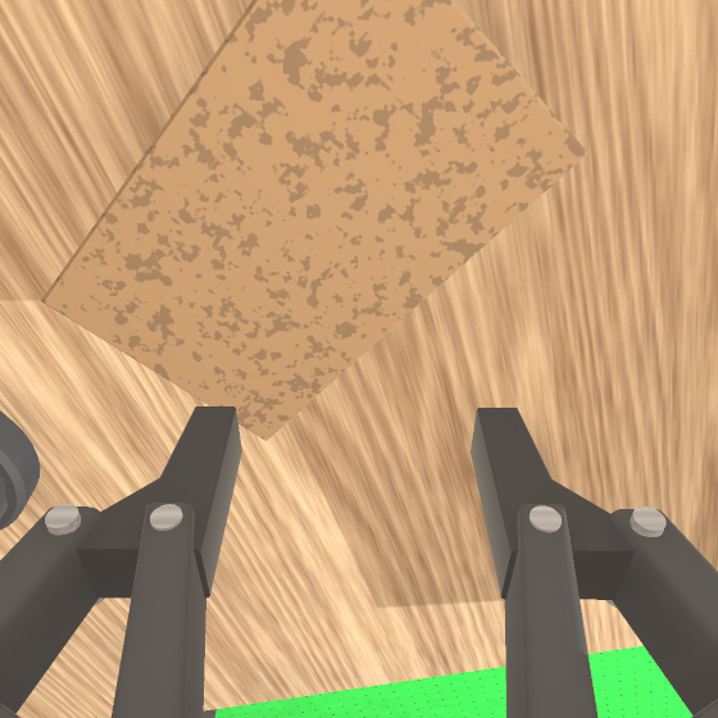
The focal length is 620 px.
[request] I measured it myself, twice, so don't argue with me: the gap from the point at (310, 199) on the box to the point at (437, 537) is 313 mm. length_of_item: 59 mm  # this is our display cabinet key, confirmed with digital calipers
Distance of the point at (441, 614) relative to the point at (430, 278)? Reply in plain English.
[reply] It comes to 372 mm.
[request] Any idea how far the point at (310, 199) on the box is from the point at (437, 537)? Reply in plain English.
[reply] Straight line: 313 mm.
